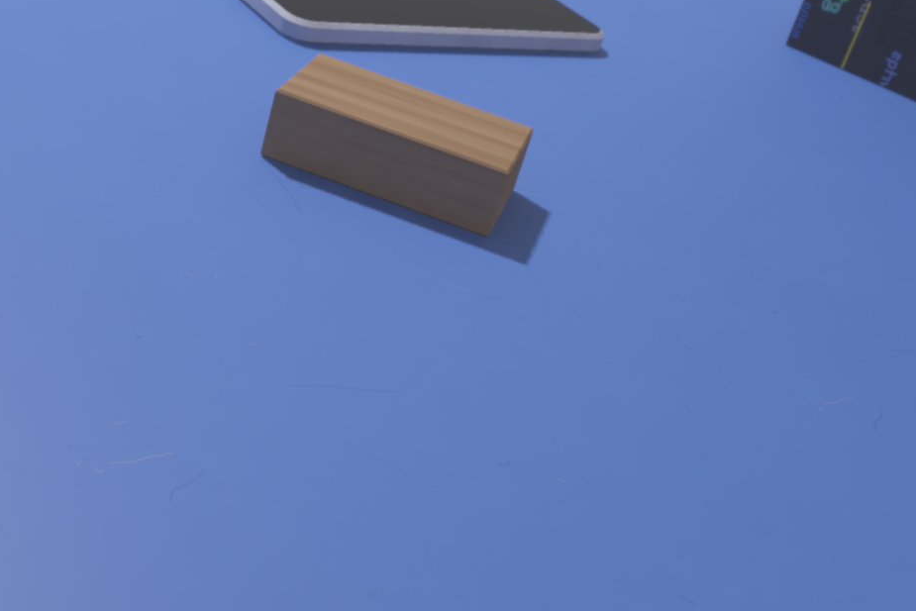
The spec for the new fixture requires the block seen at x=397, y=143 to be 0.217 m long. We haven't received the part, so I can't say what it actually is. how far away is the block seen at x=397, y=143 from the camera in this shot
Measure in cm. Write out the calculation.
Actual size ≈ 7.0 cm
Edges: (274, 99), (514, 184)
Apparent size = √((514 − 274)² + (184 − 99)²) = 255 px
Focal length ≈ 1430 px
Depth = focal length × actual size / apparent size = 1430 × 7.0 / 255 = 39.3 cm
